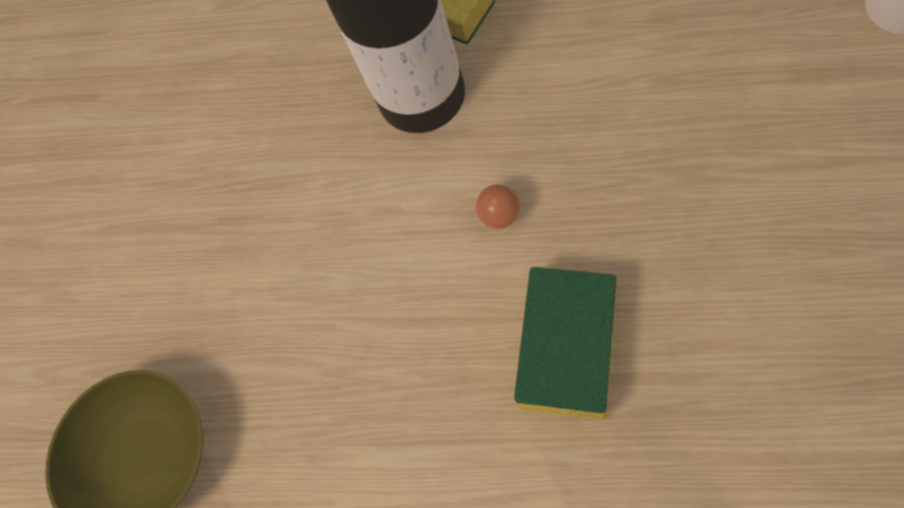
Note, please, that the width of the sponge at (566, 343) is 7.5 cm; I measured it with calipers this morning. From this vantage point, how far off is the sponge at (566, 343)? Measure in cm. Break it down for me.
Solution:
True span ~ 7.5 cm (given)
Edge pixels: (521, 338), (610, 347)
Span in the image = sqrt((610 - 521)**2 + (347 - 338)**2) = 89 px
Focal length ~ 900 px
Depth = focal length * true span / span in the image = 900 * 7.5 / 89 = 75.8 cm
